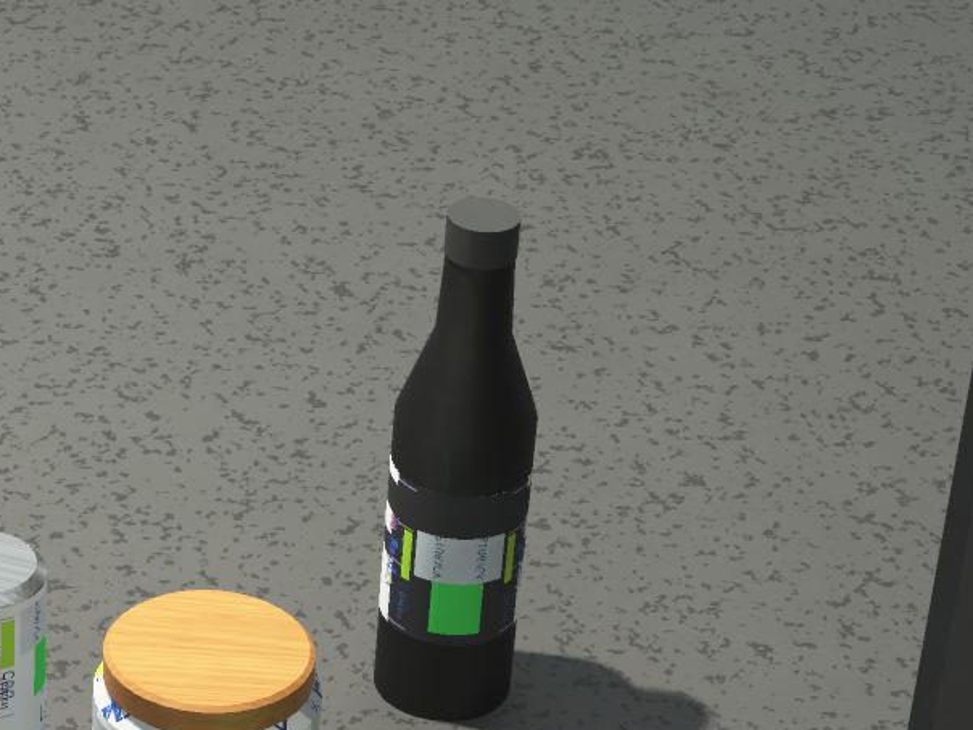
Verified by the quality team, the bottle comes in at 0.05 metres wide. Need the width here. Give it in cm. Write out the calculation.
Actual size = 5.0 cm (given)
So the width is 5.0 cm.
